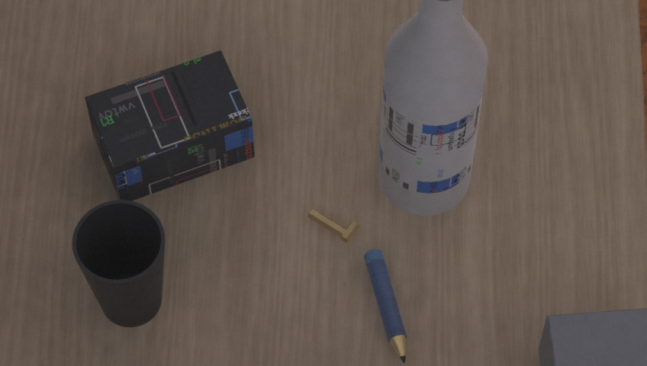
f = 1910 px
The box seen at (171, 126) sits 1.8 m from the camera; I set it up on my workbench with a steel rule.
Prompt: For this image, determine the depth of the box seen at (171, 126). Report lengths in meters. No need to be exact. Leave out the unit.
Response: 1.8

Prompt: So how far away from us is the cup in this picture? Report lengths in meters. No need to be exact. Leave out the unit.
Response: 1.8

